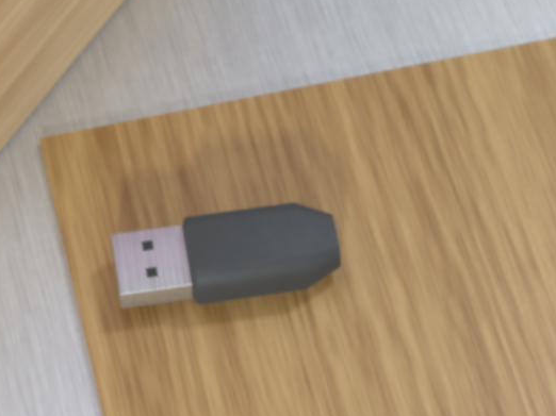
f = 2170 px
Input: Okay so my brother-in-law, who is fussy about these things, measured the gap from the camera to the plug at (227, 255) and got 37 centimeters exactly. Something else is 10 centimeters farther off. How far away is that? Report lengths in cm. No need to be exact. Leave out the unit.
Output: 47
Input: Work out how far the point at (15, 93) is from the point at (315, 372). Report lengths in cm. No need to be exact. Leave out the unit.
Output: 8
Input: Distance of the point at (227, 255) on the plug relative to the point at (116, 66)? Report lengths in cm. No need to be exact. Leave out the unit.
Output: 6
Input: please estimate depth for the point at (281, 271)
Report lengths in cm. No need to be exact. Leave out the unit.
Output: 37
